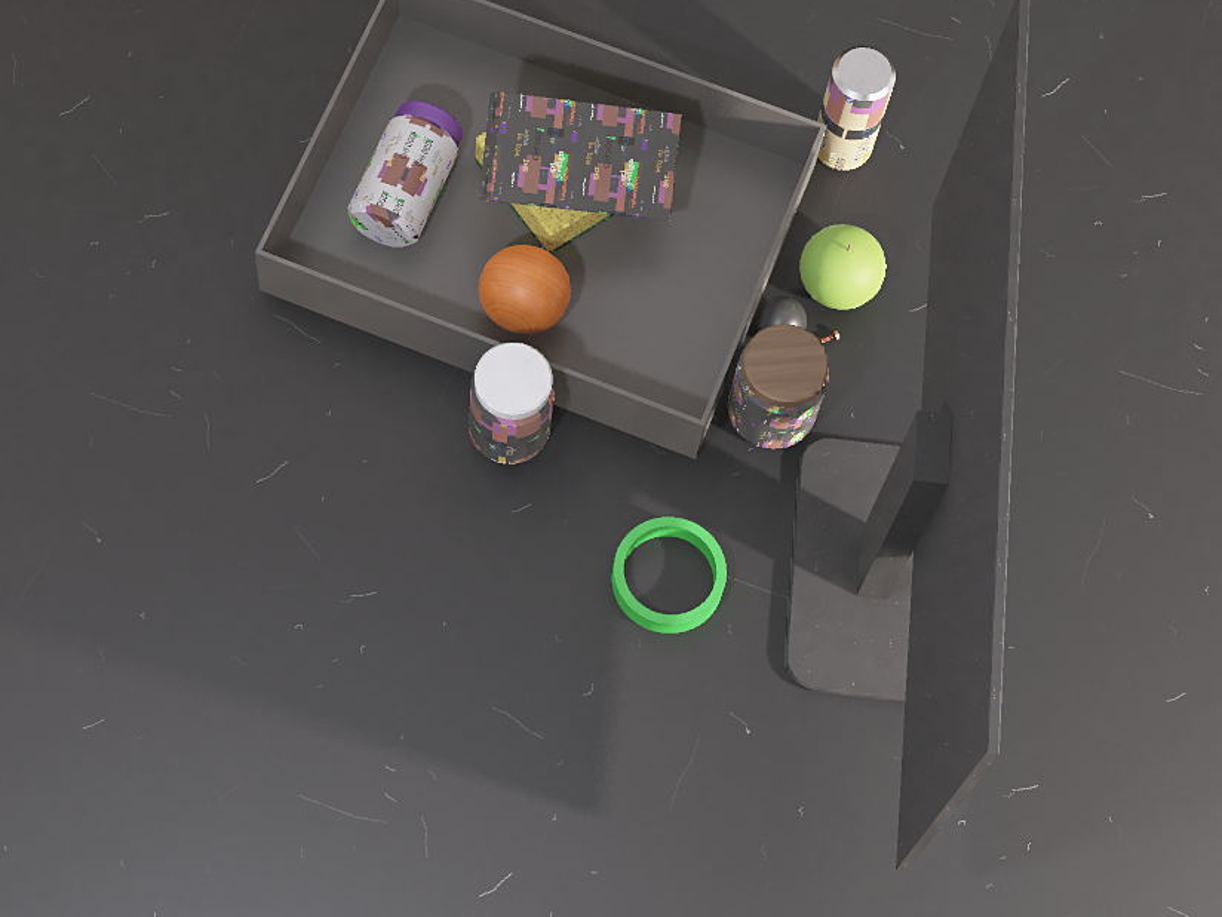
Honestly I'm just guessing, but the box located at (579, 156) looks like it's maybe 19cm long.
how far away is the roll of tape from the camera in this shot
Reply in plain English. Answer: The camera sees the roll of tape at a depth of 217cm.
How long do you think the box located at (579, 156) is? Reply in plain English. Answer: The span of the box located at (579, 156) along its longest direction is 17cm.
